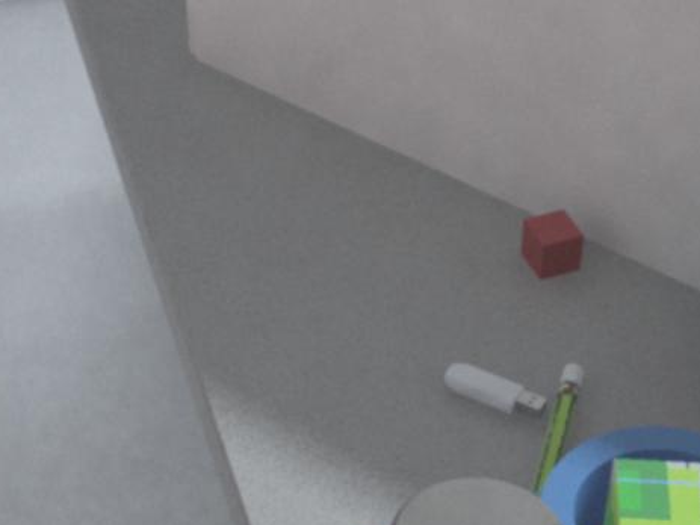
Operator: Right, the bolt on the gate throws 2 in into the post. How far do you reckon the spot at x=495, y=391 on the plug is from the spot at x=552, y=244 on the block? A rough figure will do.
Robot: 4 in
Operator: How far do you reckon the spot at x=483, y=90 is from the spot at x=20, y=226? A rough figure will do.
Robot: 51 in
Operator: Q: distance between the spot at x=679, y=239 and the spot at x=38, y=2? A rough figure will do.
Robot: 69 in
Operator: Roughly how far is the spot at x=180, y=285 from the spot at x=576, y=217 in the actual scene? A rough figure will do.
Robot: 8 in
